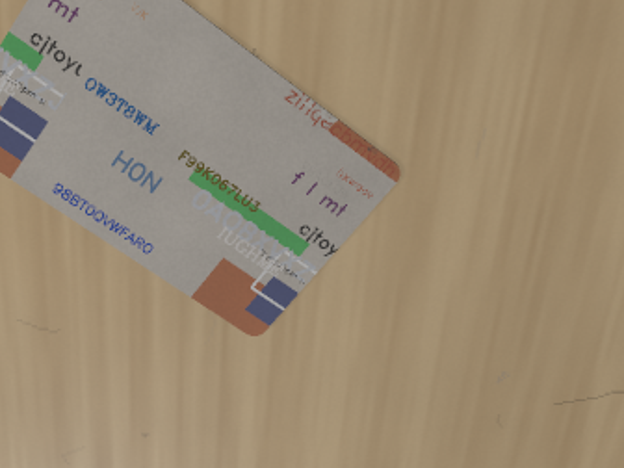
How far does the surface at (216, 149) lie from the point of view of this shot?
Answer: 19.7 cm
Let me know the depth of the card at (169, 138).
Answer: 19.5 cm
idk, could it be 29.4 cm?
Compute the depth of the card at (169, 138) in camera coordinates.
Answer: 19.5 cm
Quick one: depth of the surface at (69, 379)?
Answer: 21.8 cm
